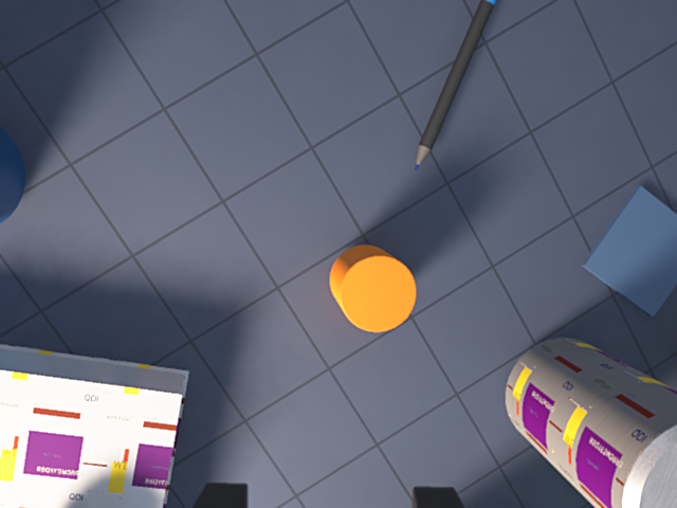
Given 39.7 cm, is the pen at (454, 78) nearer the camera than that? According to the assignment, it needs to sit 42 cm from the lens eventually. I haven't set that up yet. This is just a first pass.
yep
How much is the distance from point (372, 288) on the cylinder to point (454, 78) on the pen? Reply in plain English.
About 12 cm, straight-line.
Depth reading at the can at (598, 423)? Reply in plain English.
Maybe 26.8 cm.
